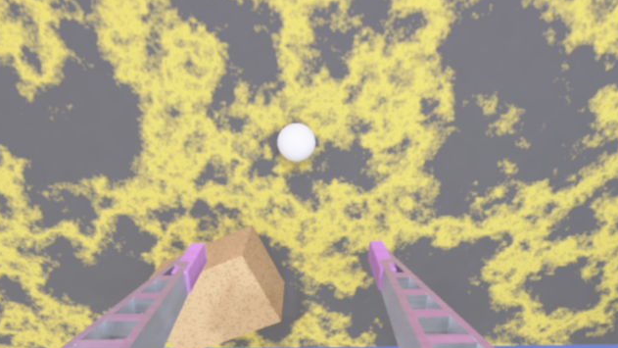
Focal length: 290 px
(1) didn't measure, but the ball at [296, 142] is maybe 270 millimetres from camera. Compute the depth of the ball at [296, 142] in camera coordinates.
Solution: 402 millimetres
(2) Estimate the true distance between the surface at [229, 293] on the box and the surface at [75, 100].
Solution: 375 millimetres
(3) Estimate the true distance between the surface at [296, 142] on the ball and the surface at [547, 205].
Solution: 465 millimetres
